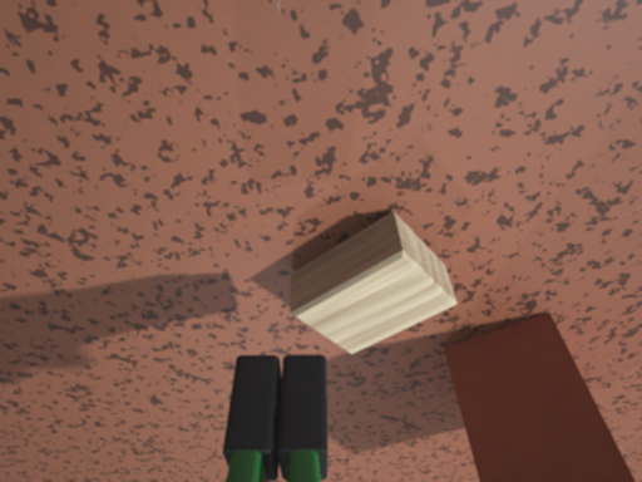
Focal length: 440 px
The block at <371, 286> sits 4.7 inches from the camera.
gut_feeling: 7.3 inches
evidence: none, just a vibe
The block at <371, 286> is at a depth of 4.7 inches.
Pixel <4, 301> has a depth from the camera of 5.7 inches.
